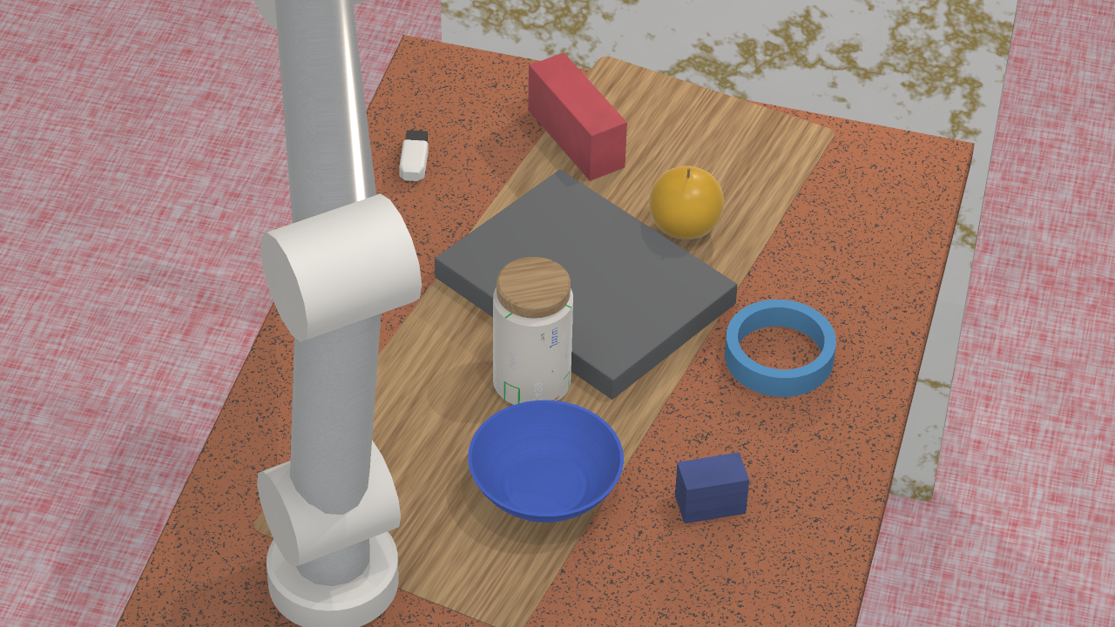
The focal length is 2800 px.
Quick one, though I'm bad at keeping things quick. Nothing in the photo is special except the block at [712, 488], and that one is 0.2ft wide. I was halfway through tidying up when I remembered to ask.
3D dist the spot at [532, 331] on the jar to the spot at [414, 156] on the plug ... 1.1ft
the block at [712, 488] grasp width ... 0.2ft
